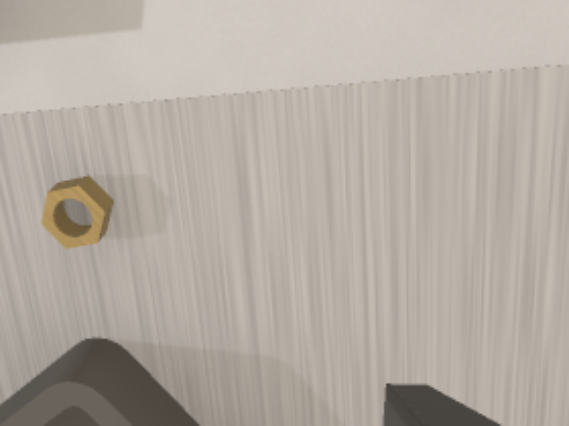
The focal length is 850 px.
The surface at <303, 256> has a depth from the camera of 0.223 m.
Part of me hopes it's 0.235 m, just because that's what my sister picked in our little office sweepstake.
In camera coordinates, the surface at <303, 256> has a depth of 0.223 m.
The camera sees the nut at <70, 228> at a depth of 0.222 m.
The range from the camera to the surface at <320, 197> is 0.217 m.
